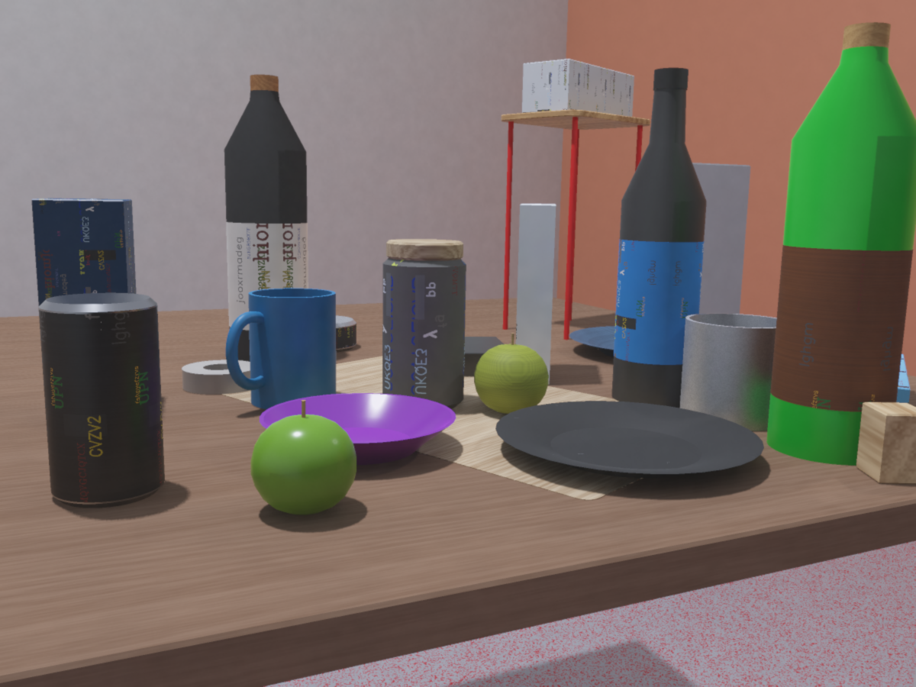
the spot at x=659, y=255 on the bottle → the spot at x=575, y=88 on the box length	432 mm
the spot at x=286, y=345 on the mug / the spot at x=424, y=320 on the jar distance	121 mm
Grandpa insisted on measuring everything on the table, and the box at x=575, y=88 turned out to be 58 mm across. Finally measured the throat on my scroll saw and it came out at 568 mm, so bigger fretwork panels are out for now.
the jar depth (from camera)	684 mm
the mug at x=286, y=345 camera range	690 mm
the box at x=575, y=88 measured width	58 mm
